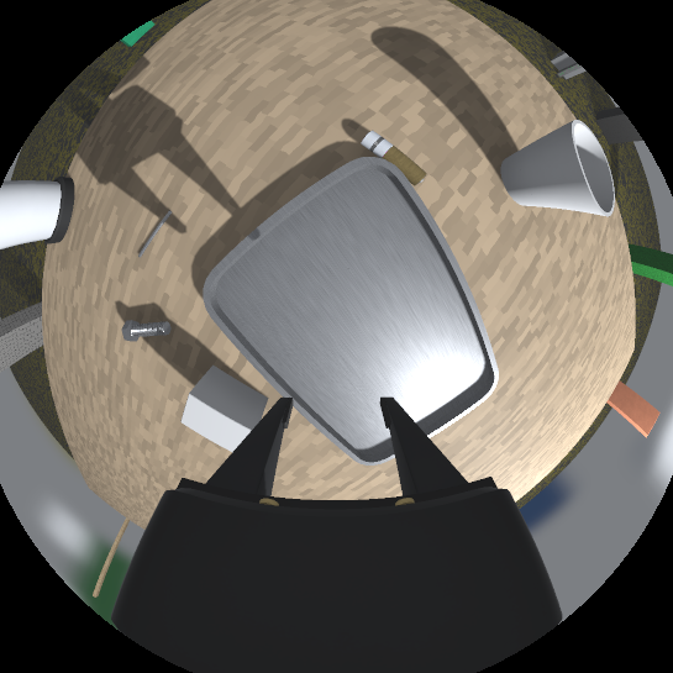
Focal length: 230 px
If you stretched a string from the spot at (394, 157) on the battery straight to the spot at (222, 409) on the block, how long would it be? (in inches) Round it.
around 9 inches

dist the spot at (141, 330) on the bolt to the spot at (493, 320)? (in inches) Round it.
around 13 inches

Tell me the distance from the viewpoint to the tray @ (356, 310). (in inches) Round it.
around 7 inches

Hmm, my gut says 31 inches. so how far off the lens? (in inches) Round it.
around 7 inches

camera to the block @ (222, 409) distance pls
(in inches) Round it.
around 6 inches

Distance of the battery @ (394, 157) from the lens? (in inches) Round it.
around 5 inches

